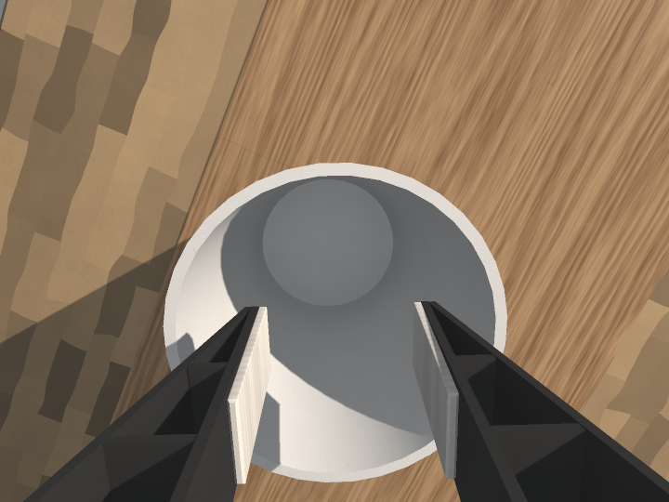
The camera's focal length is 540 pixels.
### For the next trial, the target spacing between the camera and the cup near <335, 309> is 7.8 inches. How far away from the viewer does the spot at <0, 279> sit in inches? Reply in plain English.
Somewhere near 9.2 inches.

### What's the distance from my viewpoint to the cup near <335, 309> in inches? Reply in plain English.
That's 9.2 inches.

